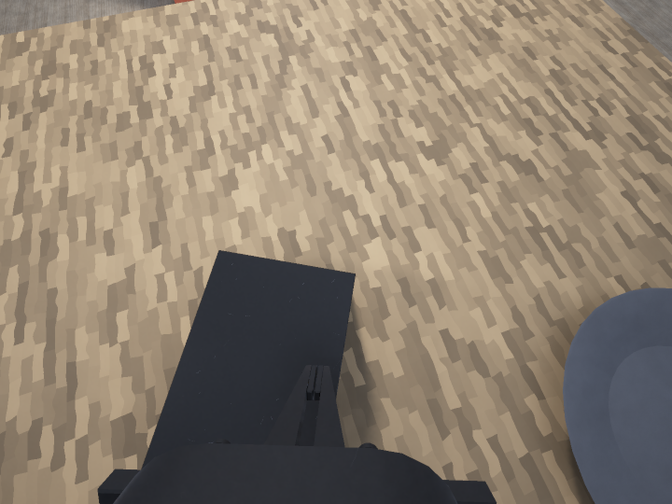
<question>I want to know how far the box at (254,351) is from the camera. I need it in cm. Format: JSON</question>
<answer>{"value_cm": 21.1}</answer>
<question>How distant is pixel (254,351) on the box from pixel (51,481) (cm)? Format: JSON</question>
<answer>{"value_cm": 22.4}</answer>
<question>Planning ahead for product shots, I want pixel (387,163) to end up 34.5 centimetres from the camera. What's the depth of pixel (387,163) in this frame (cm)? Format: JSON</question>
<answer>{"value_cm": 35.8}</answer>
